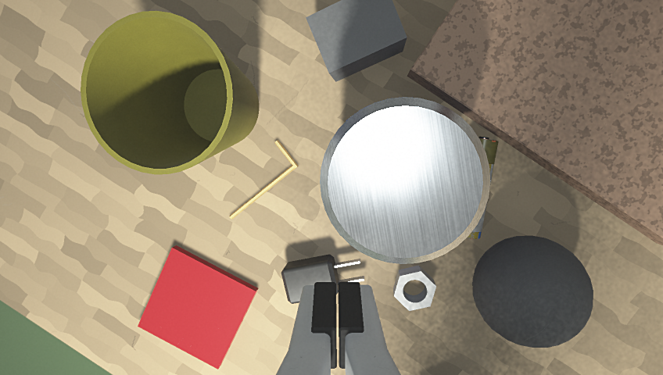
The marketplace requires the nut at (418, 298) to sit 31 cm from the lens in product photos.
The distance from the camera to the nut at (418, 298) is 28.7 cm.
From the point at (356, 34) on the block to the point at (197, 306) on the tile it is 22.3 cm.
